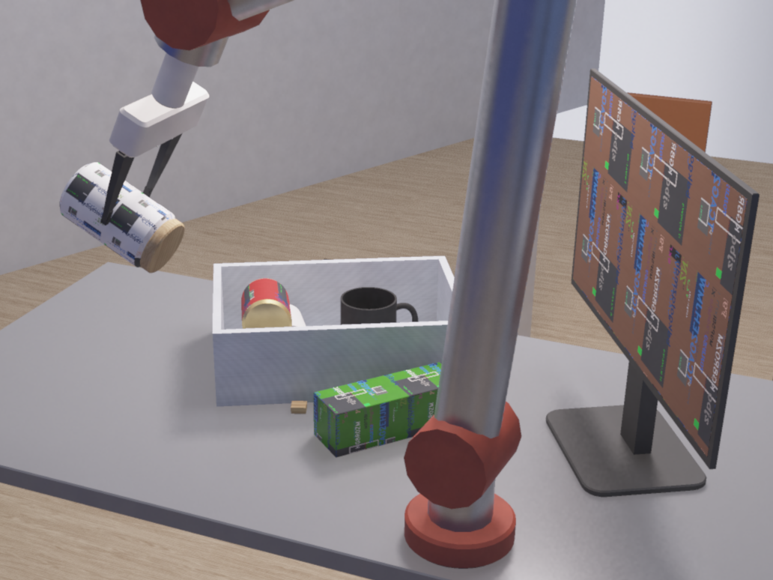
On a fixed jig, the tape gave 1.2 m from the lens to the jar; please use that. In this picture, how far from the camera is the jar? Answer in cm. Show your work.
Distance from the camera ~ 120.0 cm (given)
No estimate is needed, so the answer is 120.0 cm.
